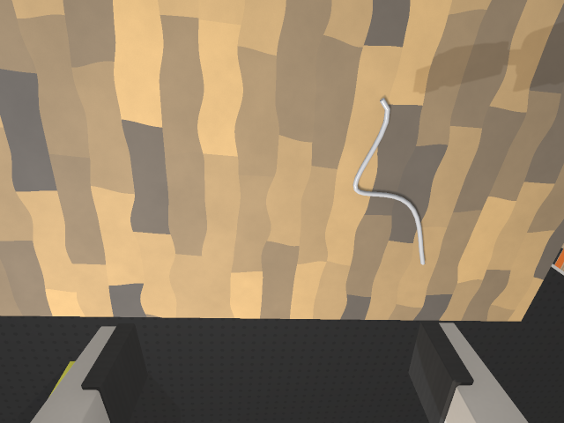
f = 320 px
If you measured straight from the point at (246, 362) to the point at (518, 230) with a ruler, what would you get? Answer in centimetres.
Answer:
159.3 cm
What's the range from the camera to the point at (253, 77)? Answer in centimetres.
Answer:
34.1 cm
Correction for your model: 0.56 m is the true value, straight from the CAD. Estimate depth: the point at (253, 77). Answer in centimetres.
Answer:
56 cm
